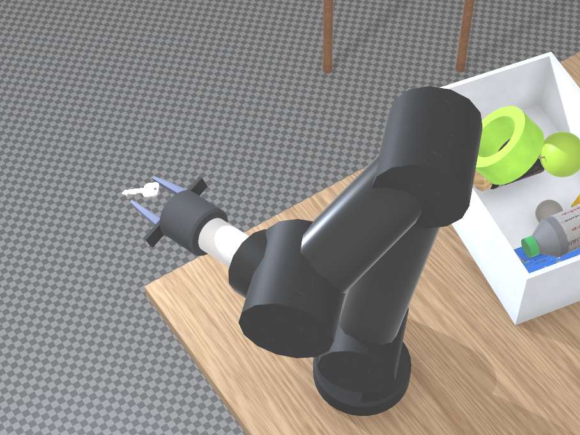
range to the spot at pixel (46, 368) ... 2.8 meters.
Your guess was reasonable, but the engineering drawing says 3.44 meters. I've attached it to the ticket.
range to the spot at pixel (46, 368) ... 3.44 meters.
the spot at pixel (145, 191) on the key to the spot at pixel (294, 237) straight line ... 0.31 meters.
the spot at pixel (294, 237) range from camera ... 1.6 meters.
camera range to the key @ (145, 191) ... 1.8 meters.
